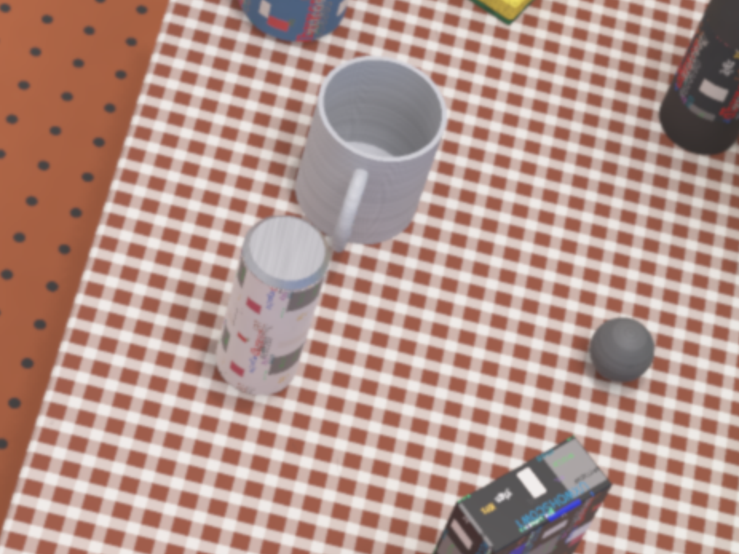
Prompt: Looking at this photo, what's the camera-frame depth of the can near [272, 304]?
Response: 4.6 feet

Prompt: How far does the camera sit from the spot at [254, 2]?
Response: 5.4 feet

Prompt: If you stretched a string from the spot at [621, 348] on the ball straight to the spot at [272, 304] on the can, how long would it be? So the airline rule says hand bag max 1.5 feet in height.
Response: 0.8 feet

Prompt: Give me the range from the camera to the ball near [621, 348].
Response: 5 feet

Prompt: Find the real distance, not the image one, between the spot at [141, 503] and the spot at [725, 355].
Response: 1.4 feet

